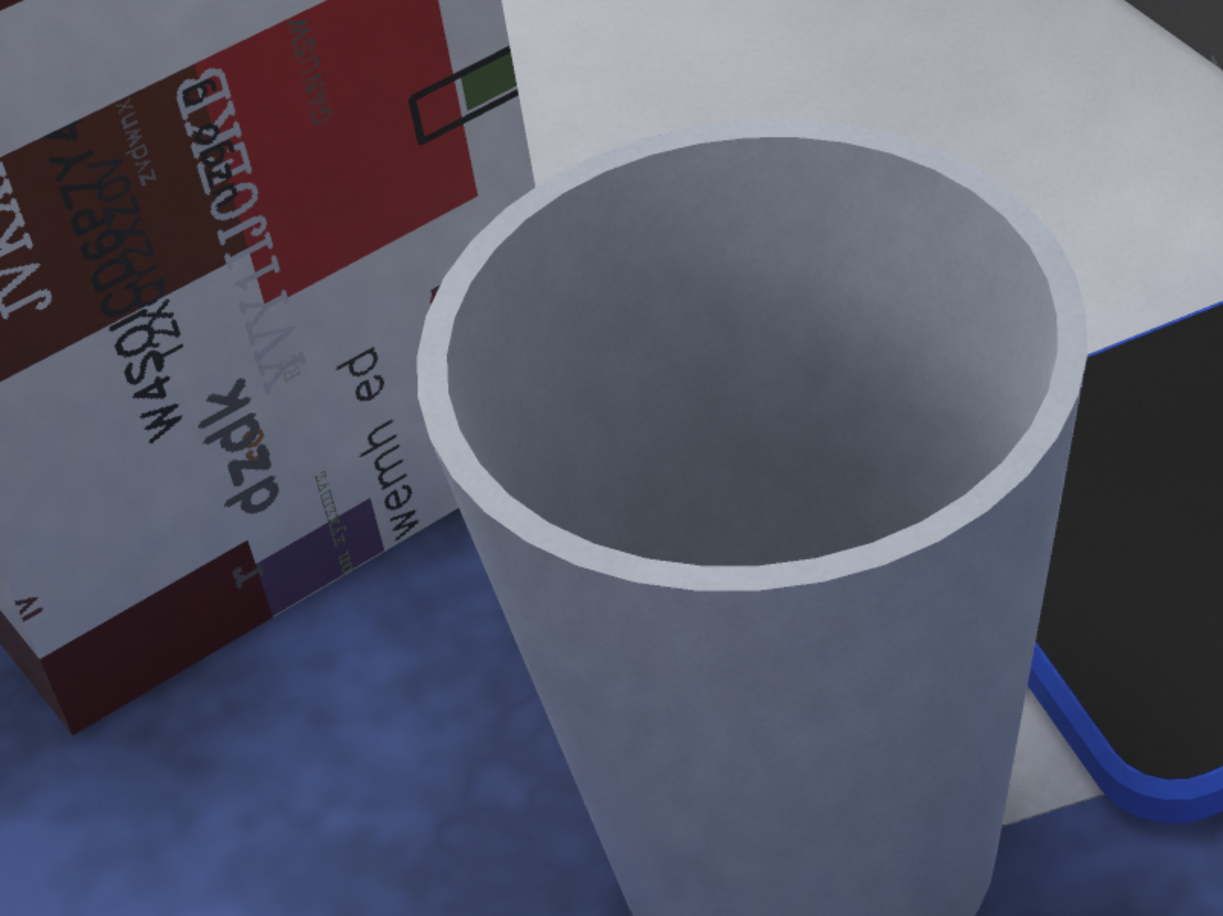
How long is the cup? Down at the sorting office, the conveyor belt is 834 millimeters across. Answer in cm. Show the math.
Depth ≈ 30.6 cm
Opposite edges: (658, 135), (983, 900)
Size in the image = √((983 - 658)² + (900 - 135)²) = 831 px
Focal length ≈ 2680 px
Real size = depth · size in the image / focal length = 30.6 · 831 / 2680 = 9.5 cm
